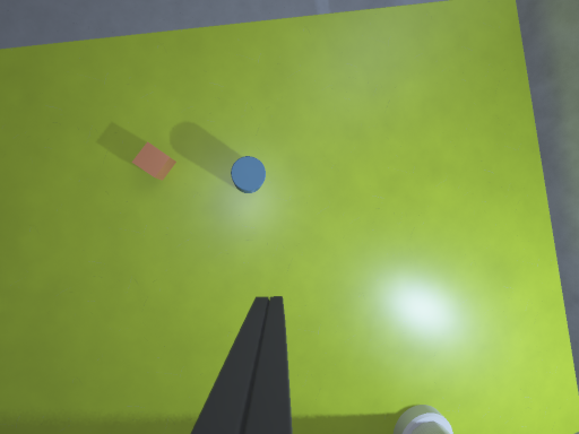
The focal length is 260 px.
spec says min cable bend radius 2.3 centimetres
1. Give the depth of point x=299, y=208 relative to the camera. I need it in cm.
36.7
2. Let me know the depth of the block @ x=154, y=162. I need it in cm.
30.7
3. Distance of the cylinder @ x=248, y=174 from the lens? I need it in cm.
30.3
